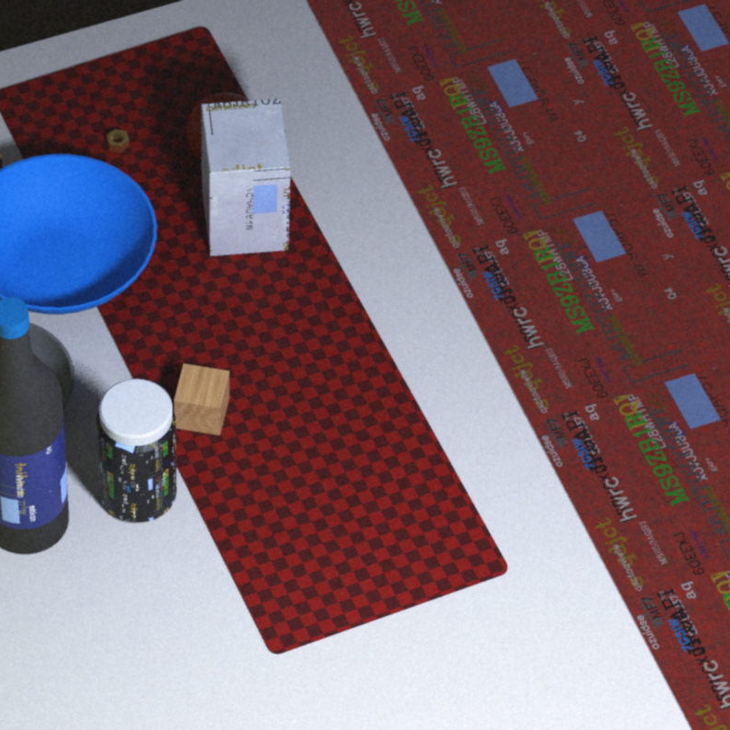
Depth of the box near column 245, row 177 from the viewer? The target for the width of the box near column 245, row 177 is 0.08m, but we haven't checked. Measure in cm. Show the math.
Physical size ≈ 7.9 cm
Edges: (202, 180), (289, 173)
Size in the image = √((289 - 202)² + (180 - 173)²) = 87 px
Focal length ≈ 3430 px
Depth = focal length × physical size / size in the image = 3430 × 7.9 / 87 = 311.5 cm
